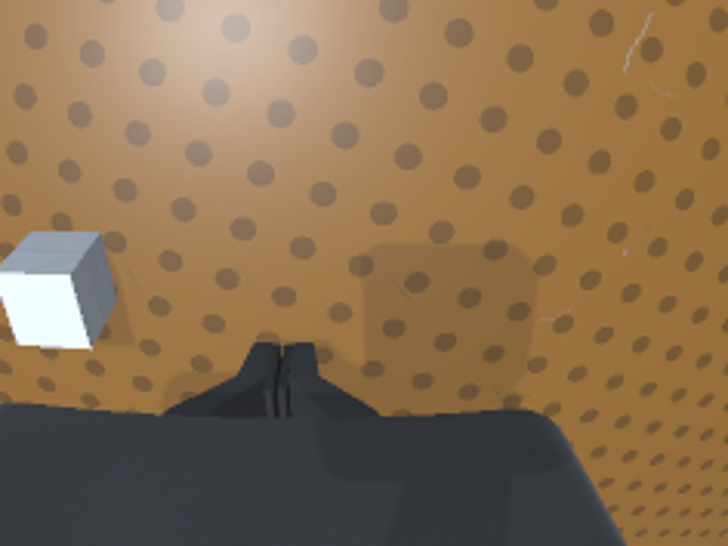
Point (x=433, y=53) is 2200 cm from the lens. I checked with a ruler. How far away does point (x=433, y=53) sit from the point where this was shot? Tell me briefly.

About 13.9 cm, going by the photo. Is 2200 cm a typo?

